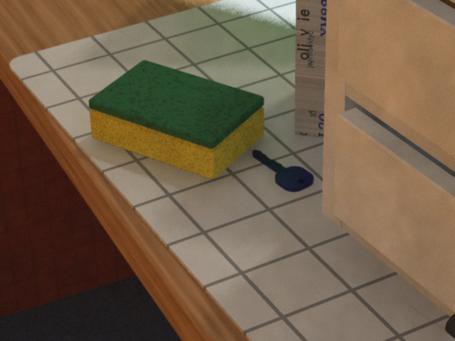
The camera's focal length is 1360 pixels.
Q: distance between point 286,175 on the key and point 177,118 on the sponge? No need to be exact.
About 7 cm, straight-line.
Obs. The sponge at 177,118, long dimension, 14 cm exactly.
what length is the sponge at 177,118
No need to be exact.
14 cm end to end.
